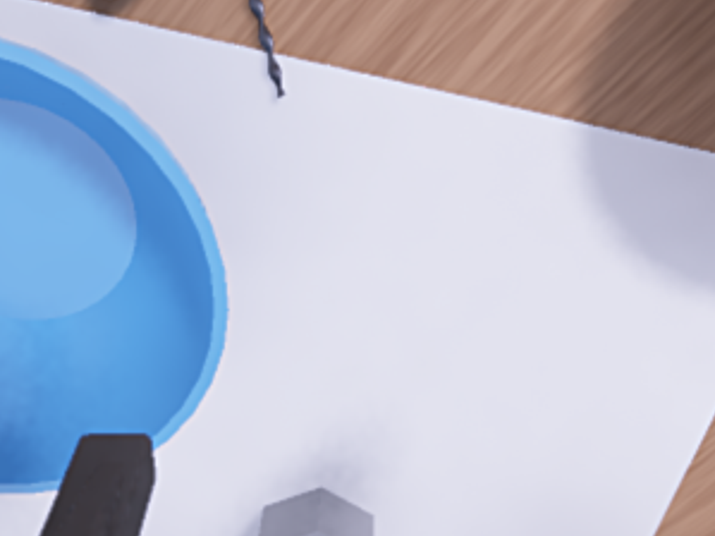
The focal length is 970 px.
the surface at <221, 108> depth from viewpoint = 0.219 metres
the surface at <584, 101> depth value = 0.216 metres
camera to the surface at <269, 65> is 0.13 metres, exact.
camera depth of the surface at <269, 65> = 0.13 metres
